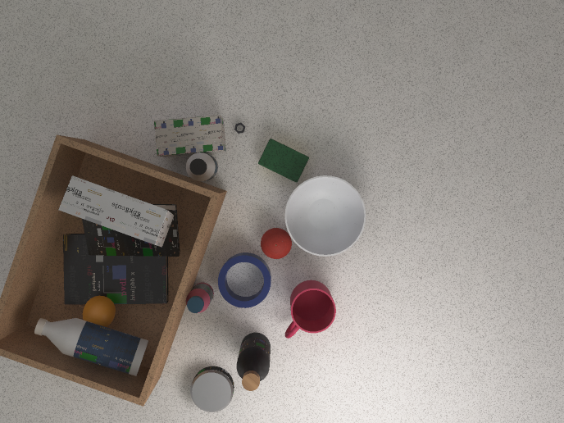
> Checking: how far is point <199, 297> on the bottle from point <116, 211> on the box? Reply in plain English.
A string stretched from point <199, 297> on the bottle to point <116, 211> on the box would measure 0.224 metres.
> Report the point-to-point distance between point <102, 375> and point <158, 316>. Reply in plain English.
From point <102, 375> to point <158, 316> it is 0.167 metres.
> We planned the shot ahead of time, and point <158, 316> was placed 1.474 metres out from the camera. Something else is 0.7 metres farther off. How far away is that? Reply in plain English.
That comes to 2.174 metres.
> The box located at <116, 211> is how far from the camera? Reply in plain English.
Relative to the camera, the box located at <116, 211> sits at a depth of 1.251 metres.
